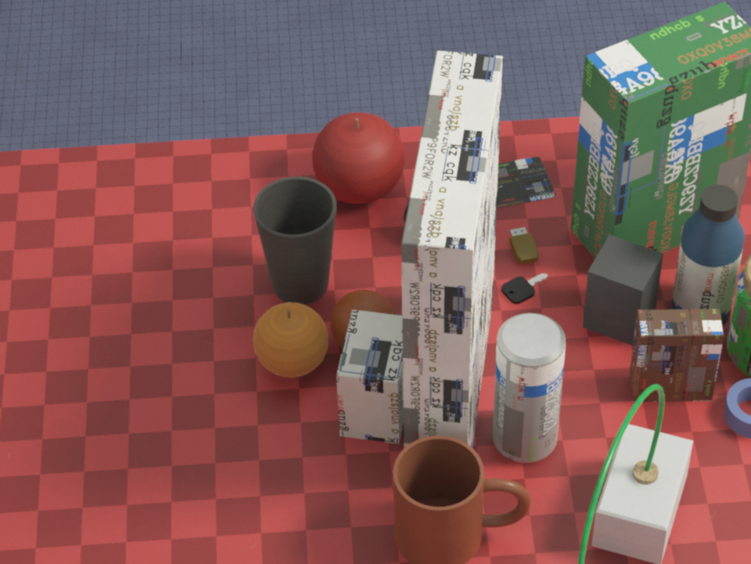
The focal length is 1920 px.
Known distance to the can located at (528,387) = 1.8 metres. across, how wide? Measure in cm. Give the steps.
Depth ≈ 180.0 cm (from the question)
Opposite edges: (495, 386), (560, 389)
Span in pixels = sqrt((560 - 495)^2 + (389 - 386)^2) = 65 px
True span = depth * span in pixels / focal length = 180.0 * 65 / 1920 = 6.1 cm
